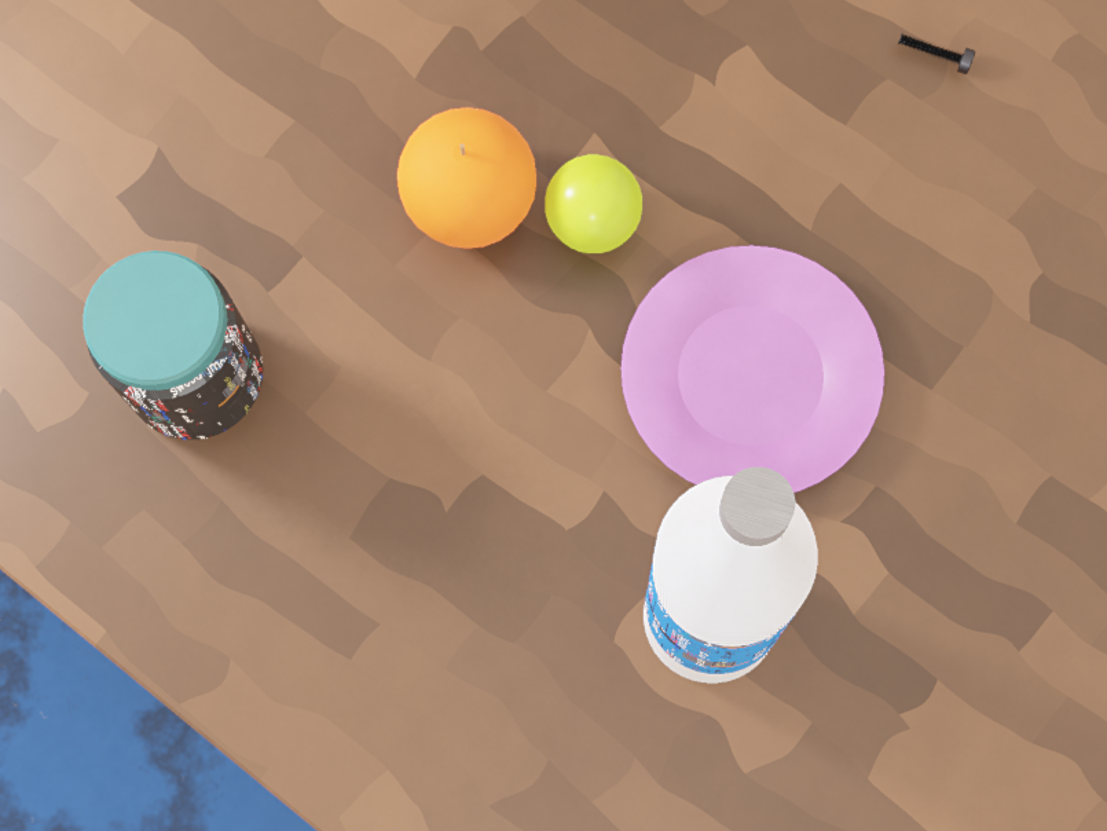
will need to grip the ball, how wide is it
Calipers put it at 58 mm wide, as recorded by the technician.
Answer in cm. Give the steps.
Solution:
Physical span ≈ 5.8 cm (given)
Answer: 5.8 cm
